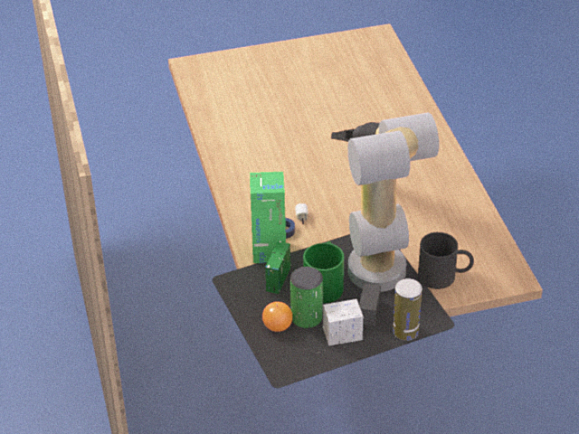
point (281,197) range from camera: 281 centimeters
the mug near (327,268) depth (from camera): 288 centimeters
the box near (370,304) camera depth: 277 centimeters
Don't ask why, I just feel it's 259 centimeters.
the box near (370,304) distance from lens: 277 centimeters
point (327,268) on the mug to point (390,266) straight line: 13 centimeters
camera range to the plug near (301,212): 302 centimeters
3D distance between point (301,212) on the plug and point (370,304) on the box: 34 centimeters
